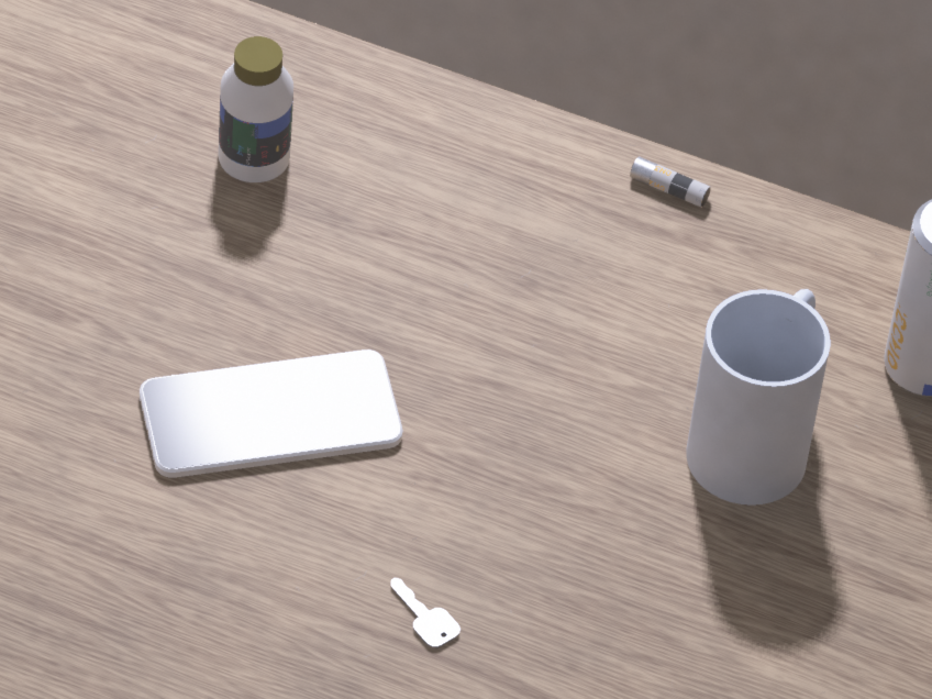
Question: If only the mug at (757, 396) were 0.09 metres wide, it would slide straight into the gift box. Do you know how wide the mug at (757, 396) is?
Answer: 0.07 metres

